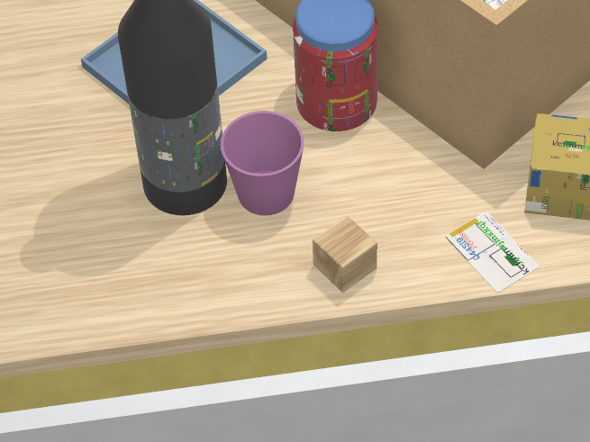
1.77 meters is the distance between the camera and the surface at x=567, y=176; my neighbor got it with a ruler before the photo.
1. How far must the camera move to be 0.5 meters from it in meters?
1.27 meters.
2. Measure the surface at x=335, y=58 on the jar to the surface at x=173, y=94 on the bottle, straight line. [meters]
Approximately 0.2 meters.
